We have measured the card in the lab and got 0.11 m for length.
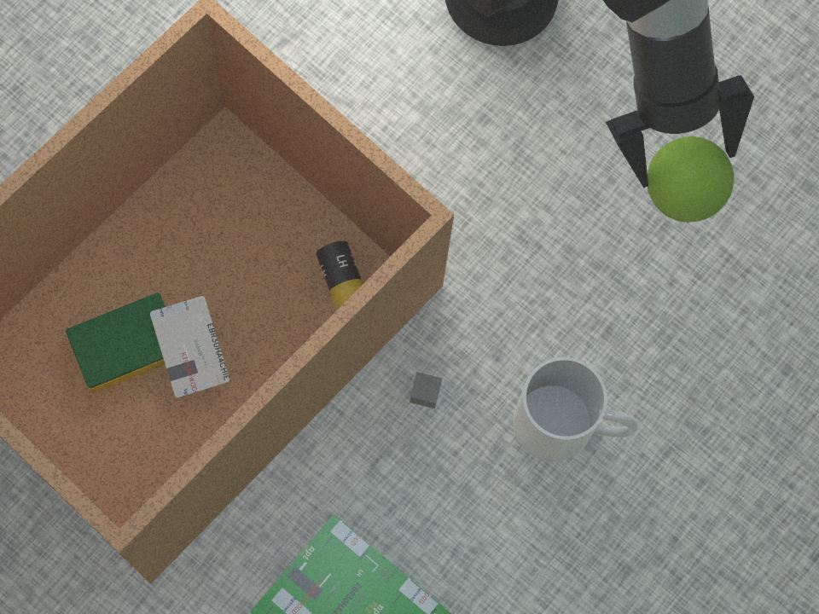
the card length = 0.11 m.
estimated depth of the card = 2.14 m.
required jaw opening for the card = 0.07 m.
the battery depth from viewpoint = 2.16 m.
